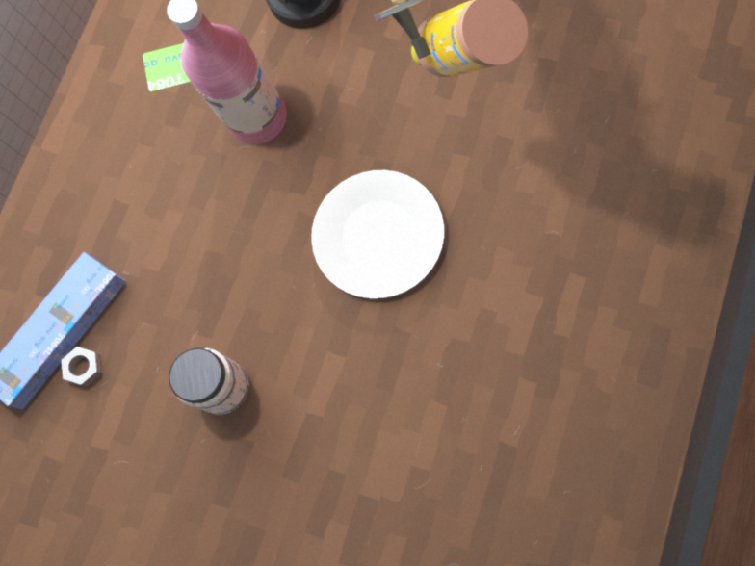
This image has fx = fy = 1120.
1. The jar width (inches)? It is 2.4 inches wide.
The answer is 2.4 inches.
